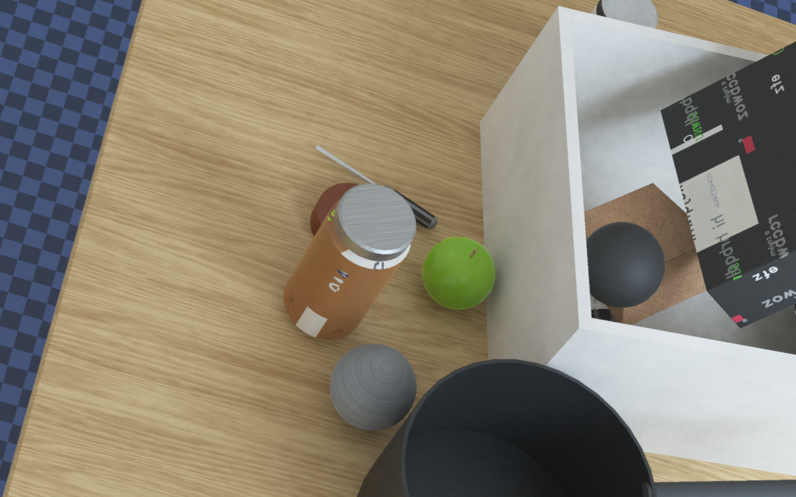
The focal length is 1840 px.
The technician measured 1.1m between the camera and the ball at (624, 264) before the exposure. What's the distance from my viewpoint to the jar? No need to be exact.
1.1m
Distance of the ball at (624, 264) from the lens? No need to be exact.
1.1m
